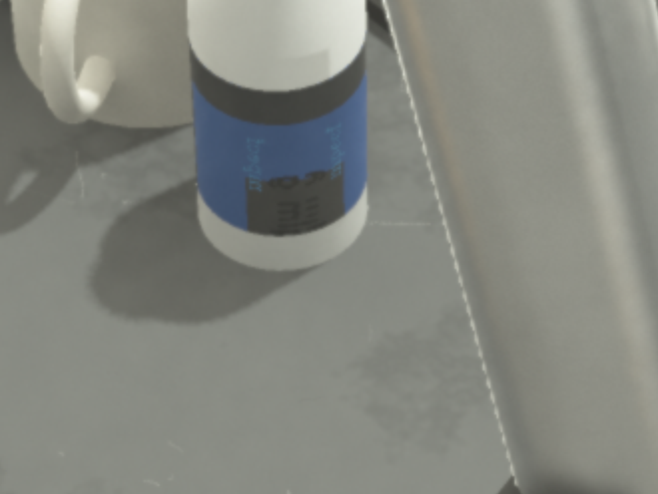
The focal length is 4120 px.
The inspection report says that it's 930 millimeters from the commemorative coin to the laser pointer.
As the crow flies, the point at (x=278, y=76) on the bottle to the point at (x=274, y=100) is 10 millimeters.
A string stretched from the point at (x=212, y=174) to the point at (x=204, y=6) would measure 63 millimeters.
